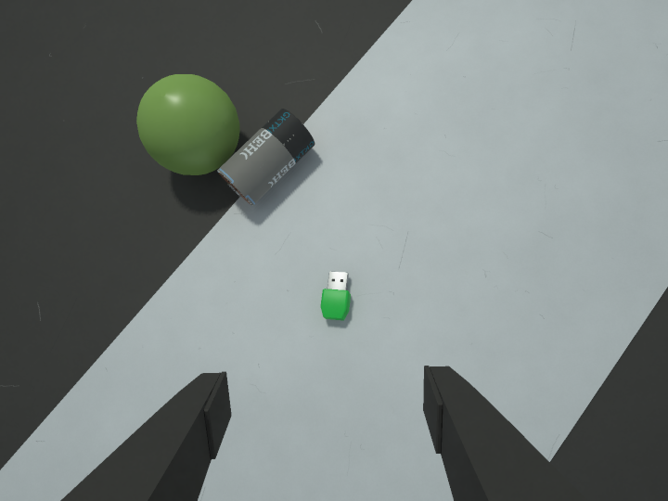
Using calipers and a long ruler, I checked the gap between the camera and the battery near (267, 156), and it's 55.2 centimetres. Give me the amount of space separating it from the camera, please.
It's 55.2 centimetres away.
